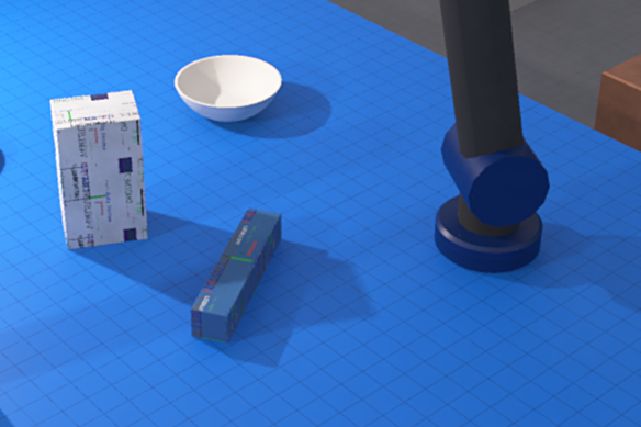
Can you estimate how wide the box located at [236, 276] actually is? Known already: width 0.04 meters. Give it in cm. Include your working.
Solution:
Real span = 4.0 cm (as stated)
Answer: 4.0 cm
